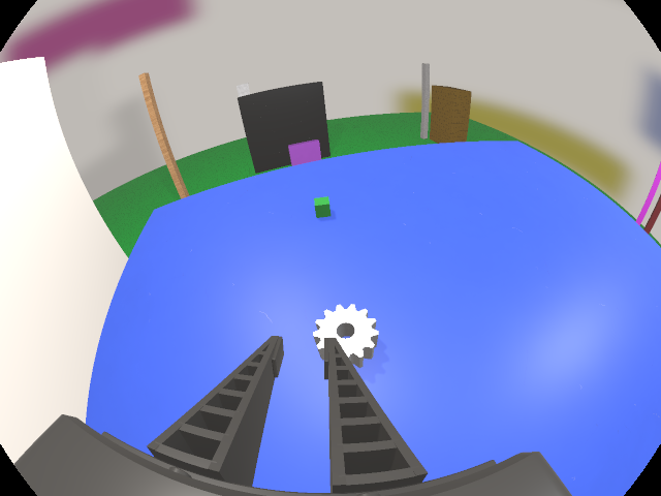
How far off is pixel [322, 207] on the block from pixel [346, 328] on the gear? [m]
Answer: 0.18 m
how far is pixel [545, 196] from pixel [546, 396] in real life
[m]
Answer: 0.4 m
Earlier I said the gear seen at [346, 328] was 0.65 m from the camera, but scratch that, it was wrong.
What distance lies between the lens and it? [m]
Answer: 0.18 m
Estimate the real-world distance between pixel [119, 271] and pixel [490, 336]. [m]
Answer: 0.72 m
